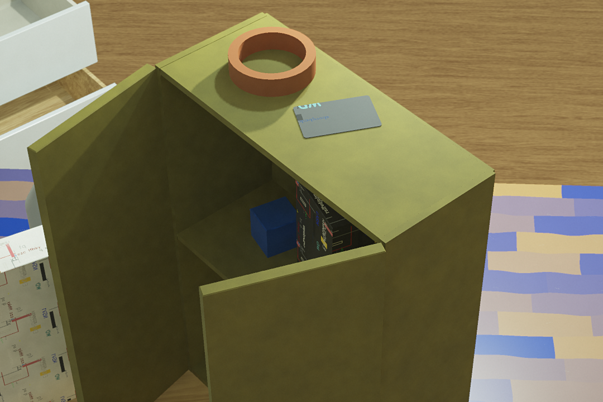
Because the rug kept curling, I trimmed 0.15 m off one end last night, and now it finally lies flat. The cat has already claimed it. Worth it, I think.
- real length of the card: 0.08 m.
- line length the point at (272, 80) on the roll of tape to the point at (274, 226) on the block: 0.24 m.
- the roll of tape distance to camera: 1.45 m.
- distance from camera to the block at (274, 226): 1.63 m.
